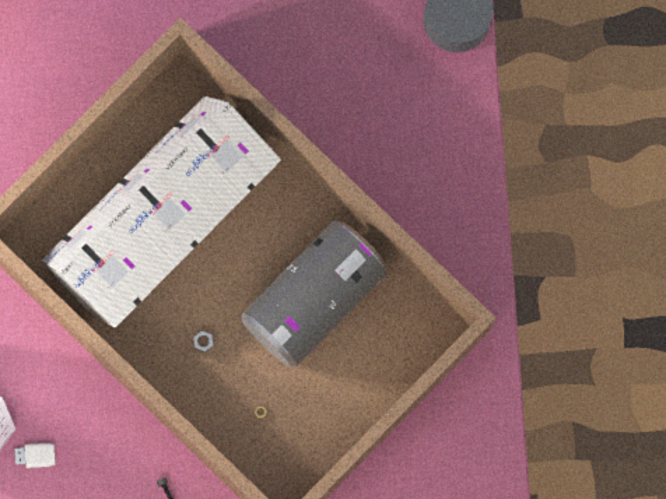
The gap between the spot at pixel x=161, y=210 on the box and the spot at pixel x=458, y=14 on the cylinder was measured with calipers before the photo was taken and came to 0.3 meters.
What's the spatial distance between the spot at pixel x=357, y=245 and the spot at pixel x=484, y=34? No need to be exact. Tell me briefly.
0.2 meters
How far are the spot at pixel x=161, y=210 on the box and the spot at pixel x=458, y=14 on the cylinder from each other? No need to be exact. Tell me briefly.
It comes to 0.3 meters.
